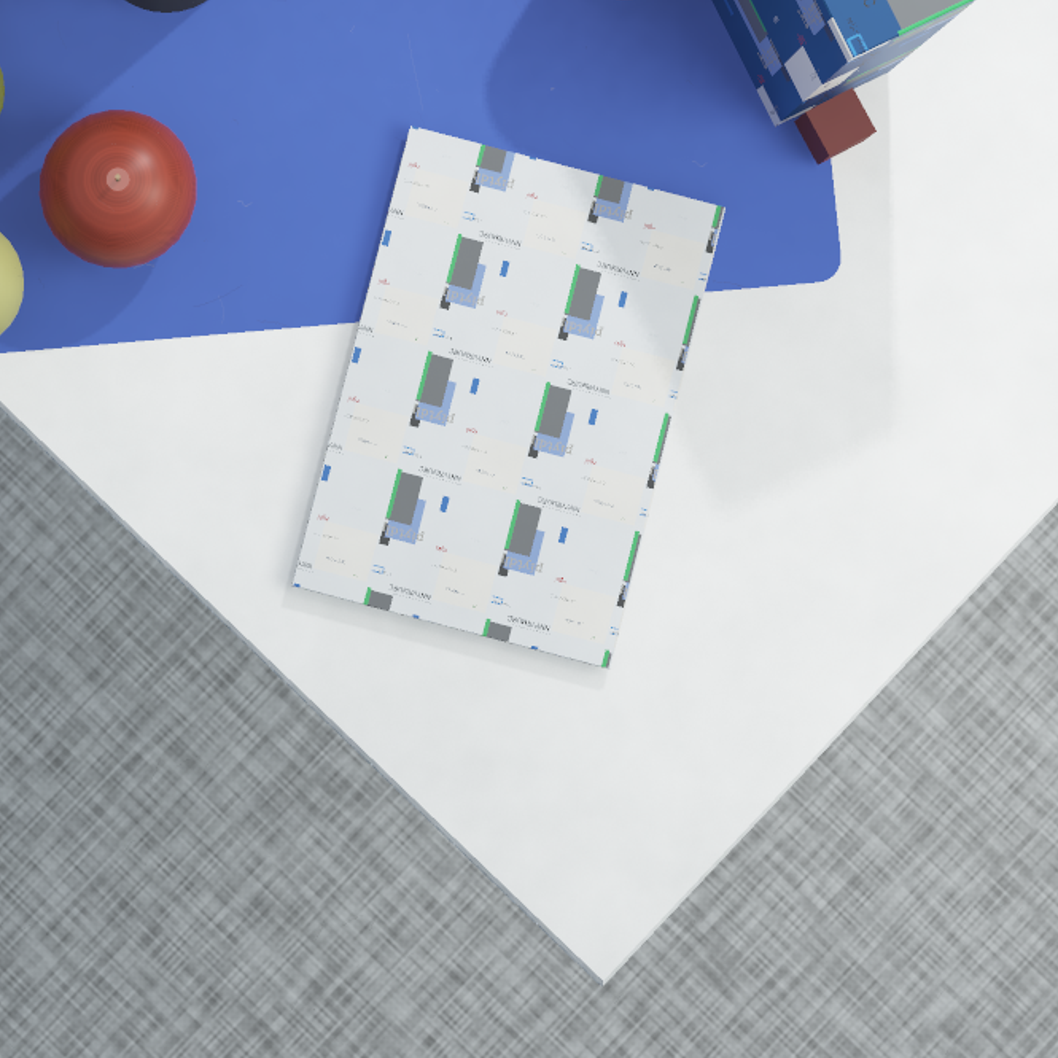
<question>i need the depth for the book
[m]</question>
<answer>1.96 m</answer>
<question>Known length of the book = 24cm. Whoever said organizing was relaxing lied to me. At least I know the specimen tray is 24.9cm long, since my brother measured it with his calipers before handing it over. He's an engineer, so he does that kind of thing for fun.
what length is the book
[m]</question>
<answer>0.24 m</answer>
